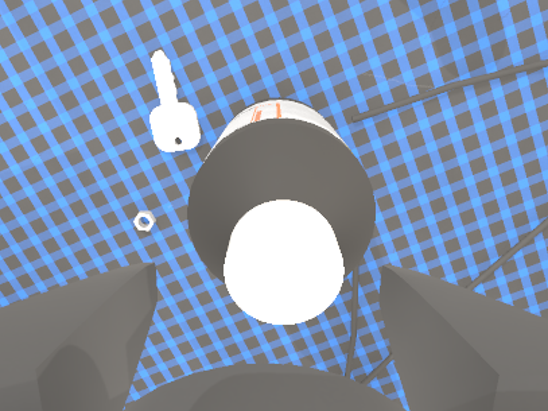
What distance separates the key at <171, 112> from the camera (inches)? 9.2 inches
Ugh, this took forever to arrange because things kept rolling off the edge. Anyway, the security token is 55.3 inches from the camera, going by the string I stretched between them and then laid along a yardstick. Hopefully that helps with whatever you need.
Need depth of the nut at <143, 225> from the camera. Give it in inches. 9.9 inches
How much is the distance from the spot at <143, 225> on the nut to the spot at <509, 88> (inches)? 8 inches
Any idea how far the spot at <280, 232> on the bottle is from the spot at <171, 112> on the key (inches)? 5.6 inches
